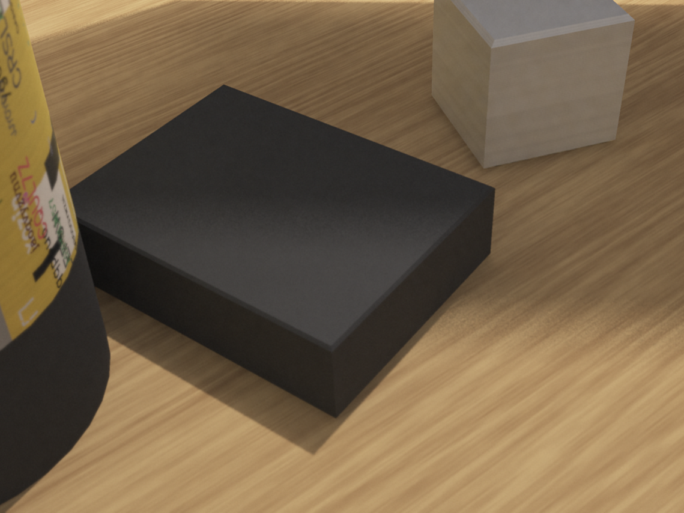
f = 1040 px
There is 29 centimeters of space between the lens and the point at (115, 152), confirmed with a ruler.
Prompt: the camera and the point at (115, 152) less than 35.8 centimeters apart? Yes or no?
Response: Yes.

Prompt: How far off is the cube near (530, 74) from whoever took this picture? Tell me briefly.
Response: The camera is 26.1 centimeters from the cube near (530, 74).

